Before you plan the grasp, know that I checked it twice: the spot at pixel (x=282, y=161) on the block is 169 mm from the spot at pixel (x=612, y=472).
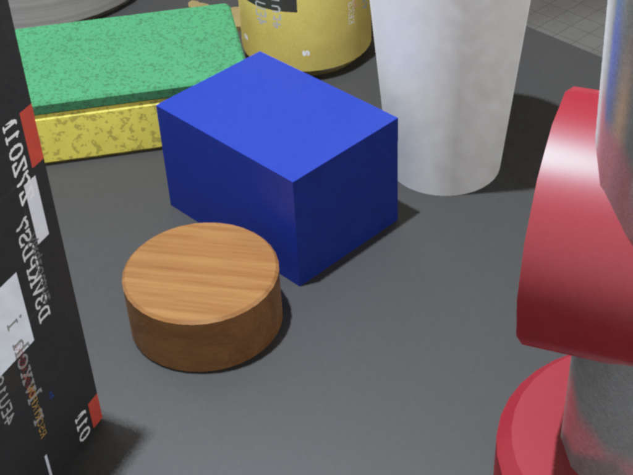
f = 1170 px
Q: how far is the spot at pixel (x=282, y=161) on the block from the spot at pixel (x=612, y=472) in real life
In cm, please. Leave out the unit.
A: 16.9
